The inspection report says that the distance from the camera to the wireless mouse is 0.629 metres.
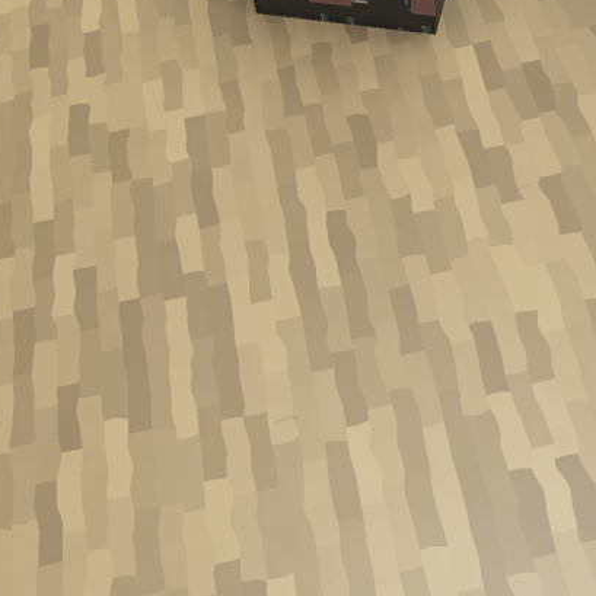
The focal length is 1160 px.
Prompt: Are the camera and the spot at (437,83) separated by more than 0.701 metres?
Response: No

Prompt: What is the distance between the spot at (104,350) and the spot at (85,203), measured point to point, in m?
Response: 0.081

